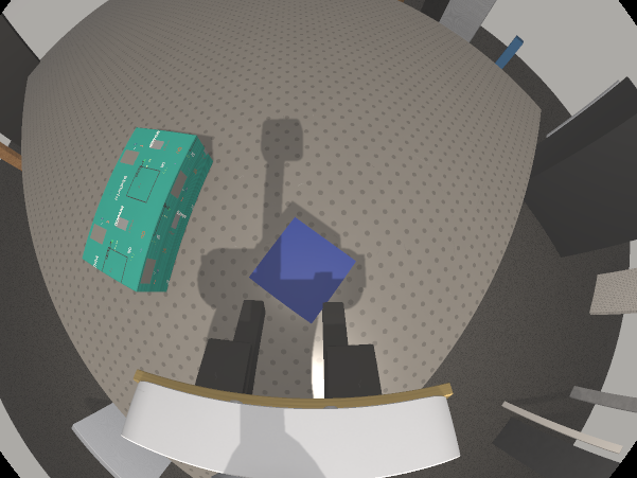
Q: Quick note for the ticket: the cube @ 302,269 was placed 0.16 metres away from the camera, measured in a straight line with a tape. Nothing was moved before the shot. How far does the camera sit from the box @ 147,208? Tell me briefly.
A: 0.16 metres from the camera.
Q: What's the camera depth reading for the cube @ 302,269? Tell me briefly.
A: 0.16 metres, as you mentioned.
